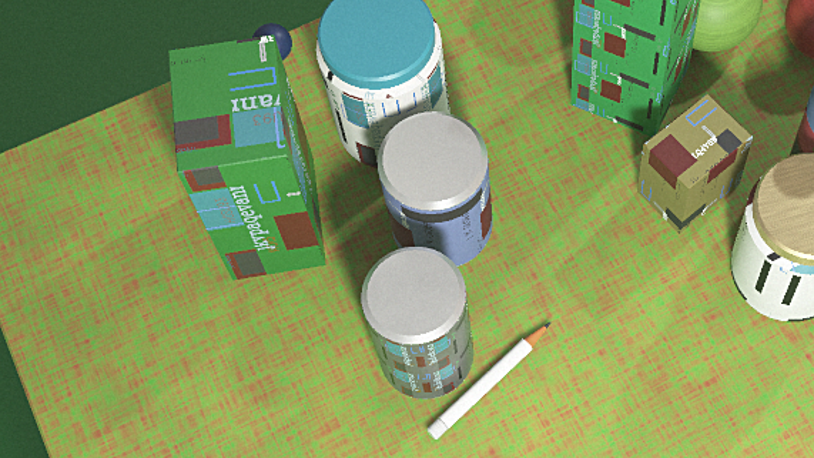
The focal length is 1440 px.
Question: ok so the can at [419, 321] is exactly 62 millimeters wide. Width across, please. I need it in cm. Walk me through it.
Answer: True size ≈ 6.2 cm (your figure)
Answer: 6.2 cm
